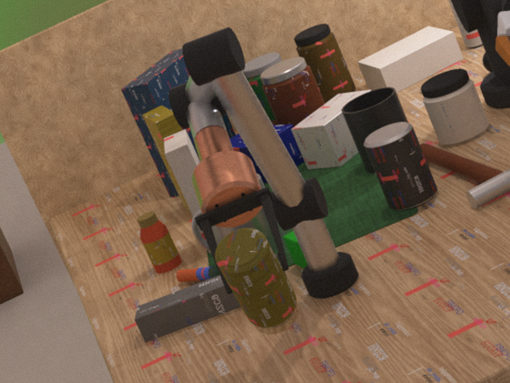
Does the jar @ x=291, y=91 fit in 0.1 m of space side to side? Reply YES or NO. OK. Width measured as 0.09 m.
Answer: YES
